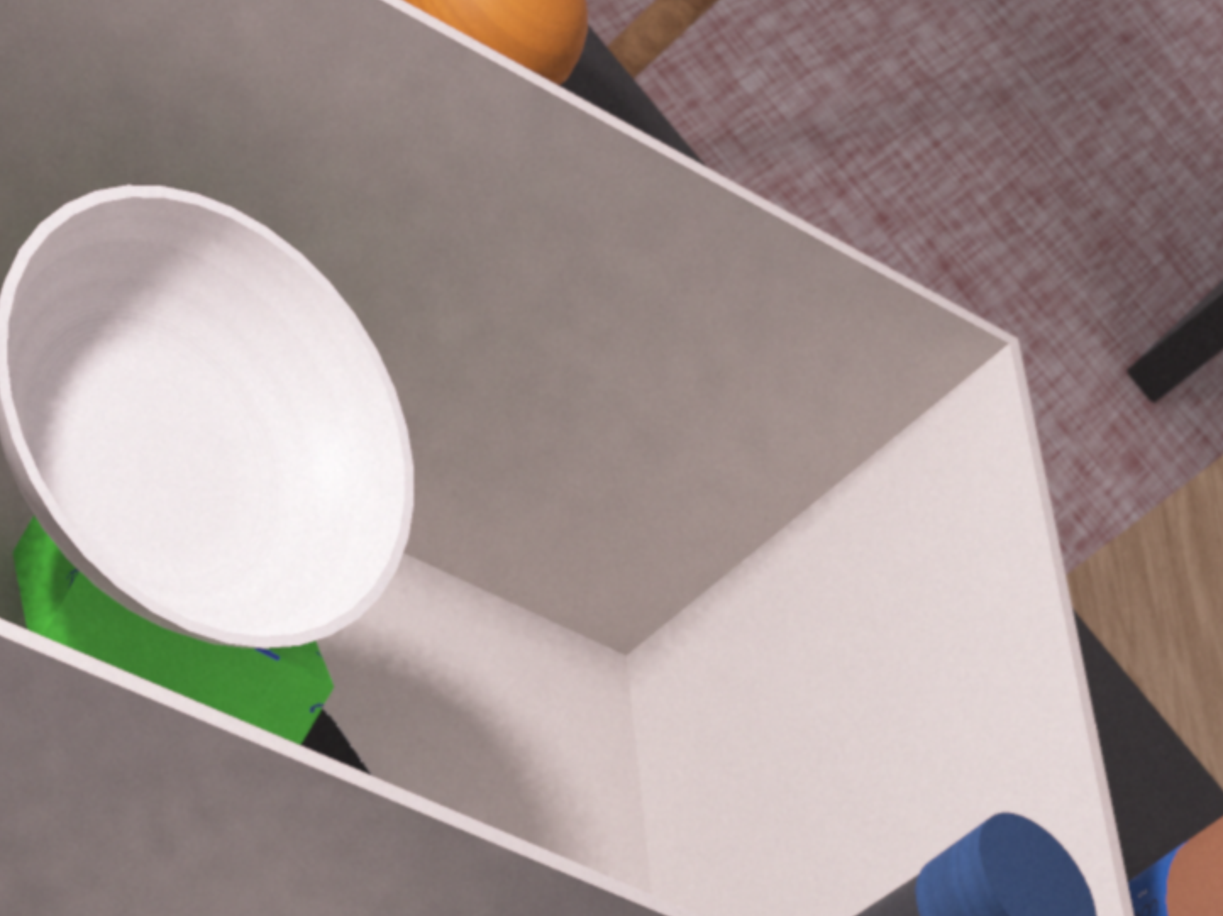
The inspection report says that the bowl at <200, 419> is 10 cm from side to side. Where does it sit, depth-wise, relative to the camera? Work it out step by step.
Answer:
True span ≈ 10.0 cm (from the question)
Opposite edges: (23, 246), (376, 598)
Span in the image = √((376 − 23)² + (598 − 246)²) = 499 px
Focal length ≈ 4100 px
Depth = focal length × true span / span in the image = 4100 × 10.0 / 499 = 82.2 cm
